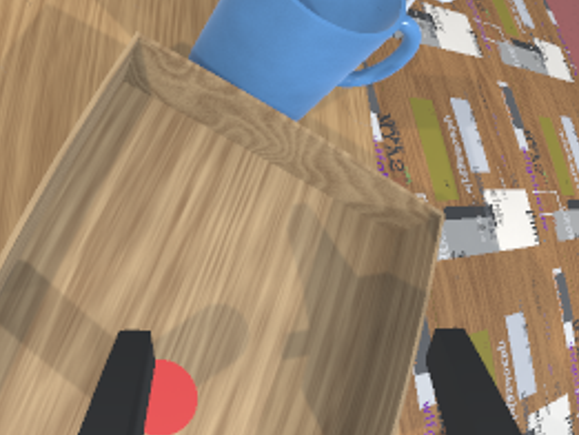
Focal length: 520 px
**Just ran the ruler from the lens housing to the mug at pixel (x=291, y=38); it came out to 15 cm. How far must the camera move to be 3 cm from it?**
12 cm

